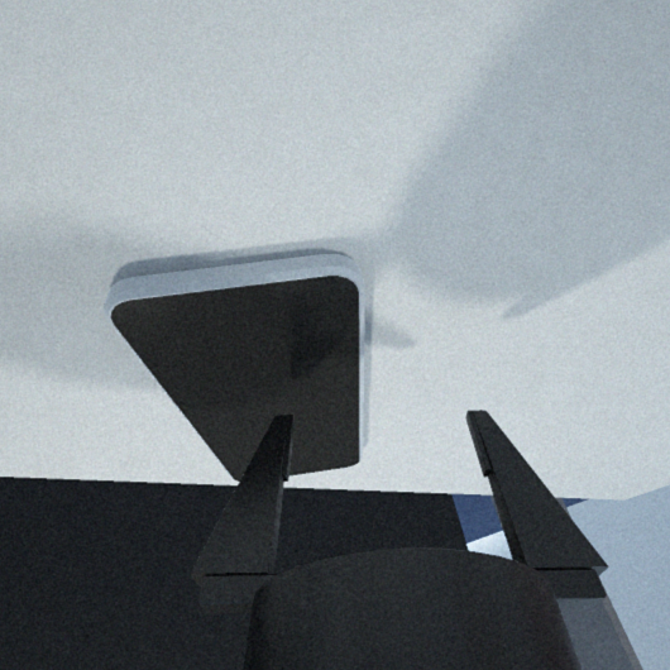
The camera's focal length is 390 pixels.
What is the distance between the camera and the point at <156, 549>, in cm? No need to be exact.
~42 centimeters
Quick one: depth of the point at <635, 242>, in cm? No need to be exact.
~12 centimeters
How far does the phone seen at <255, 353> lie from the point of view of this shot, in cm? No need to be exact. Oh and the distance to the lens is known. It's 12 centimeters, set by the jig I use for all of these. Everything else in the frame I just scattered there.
12 centimeters
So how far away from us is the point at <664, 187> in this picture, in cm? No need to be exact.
~10 centimeters
